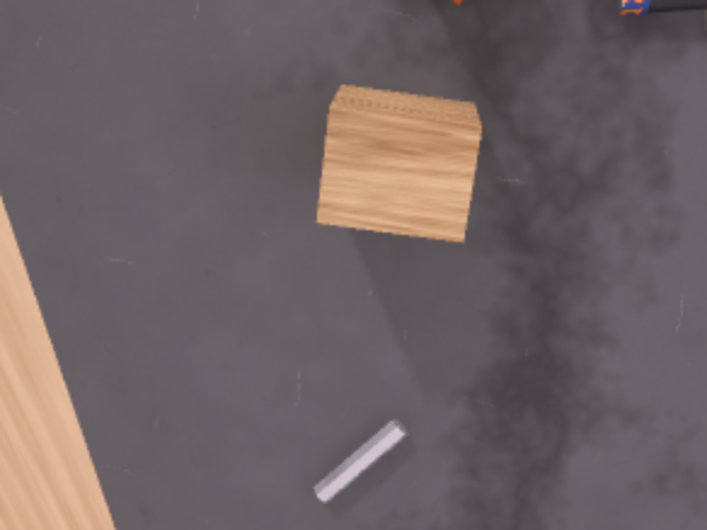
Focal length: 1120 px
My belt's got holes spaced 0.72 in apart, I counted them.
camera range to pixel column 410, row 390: 18.7 in
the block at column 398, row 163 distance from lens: 15.2 in
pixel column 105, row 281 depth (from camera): 18.4 in
